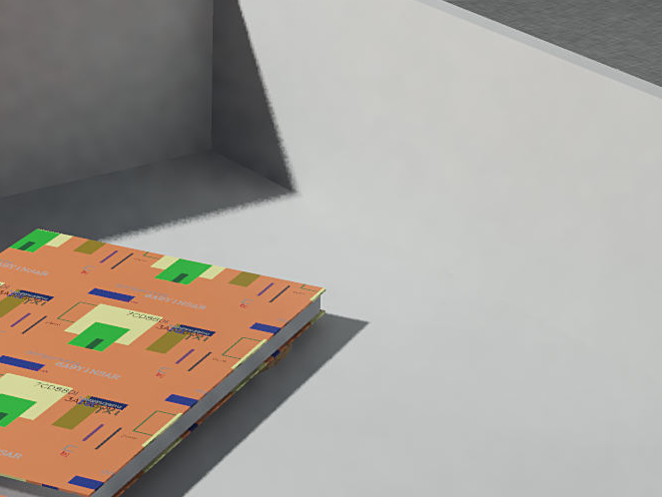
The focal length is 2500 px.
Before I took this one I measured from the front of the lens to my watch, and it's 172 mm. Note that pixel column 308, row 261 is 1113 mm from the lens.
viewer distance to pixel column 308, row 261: 1113 mm
